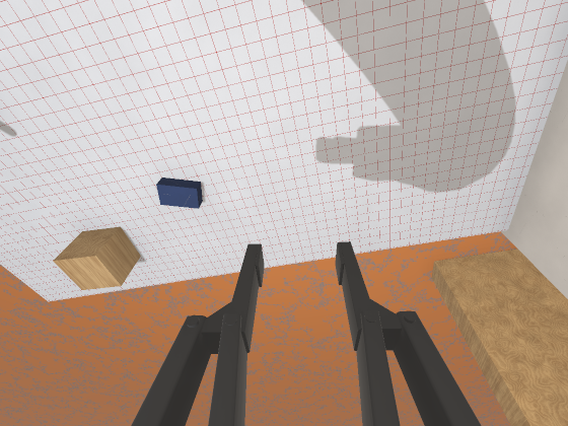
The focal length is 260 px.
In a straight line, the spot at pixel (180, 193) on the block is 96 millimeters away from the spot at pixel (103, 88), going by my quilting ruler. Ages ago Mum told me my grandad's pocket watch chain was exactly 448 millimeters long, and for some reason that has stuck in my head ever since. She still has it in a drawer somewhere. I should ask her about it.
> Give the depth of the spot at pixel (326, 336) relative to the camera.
1372 millimeters
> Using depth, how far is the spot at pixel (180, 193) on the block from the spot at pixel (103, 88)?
96 millimeters
